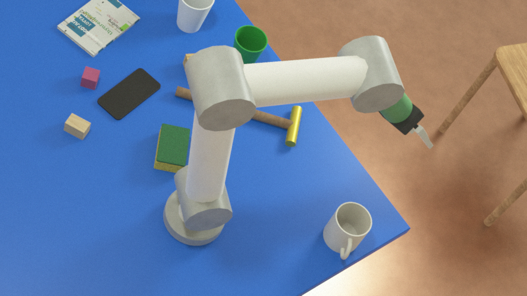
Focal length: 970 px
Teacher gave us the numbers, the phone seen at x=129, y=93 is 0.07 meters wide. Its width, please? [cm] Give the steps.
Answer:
Real size ≈ 7.0 cm (your figure)
No estimate is needed, so the answer is 7.0 cm.
